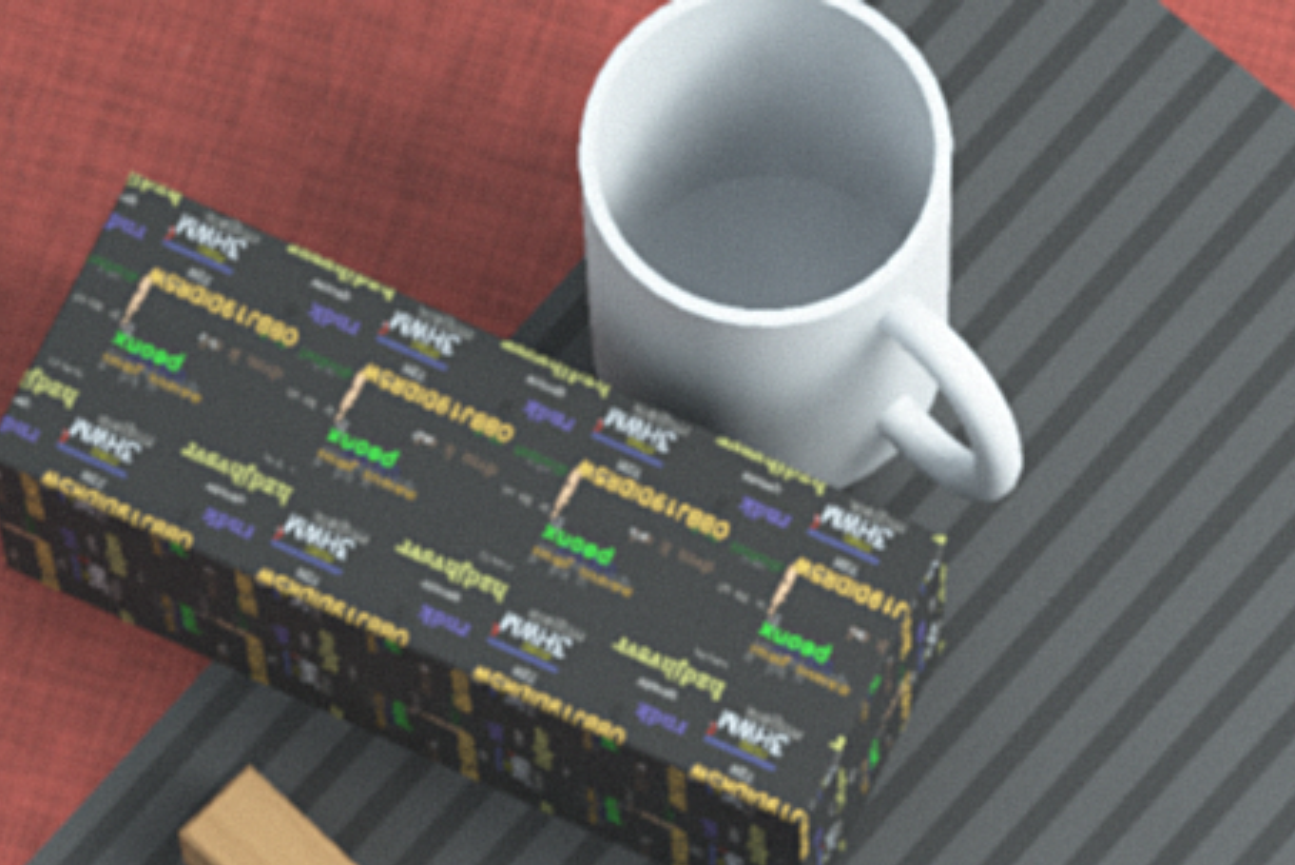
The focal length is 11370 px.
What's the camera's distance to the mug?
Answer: About 2.51 meters.
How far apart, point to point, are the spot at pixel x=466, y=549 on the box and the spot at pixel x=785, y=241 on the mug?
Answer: About 0.14 meters.
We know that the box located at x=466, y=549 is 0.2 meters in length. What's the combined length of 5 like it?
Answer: 1 meter.
